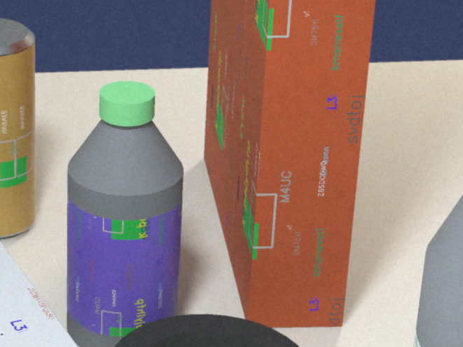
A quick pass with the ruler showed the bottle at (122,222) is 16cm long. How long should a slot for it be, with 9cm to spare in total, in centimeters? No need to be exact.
25cm

